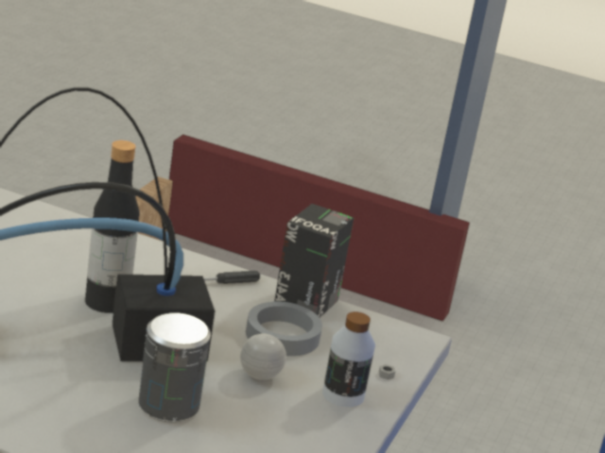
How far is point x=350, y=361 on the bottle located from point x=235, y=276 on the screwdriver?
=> 0.32 m
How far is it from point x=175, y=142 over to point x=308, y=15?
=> 2.37 m
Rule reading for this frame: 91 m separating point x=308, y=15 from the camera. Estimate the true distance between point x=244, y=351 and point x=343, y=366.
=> 0.13 m
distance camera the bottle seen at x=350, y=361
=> 1.71 m
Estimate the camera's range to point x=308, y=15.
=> That 91 m doesn't fit this picture. I'd estimate 6.28 m.
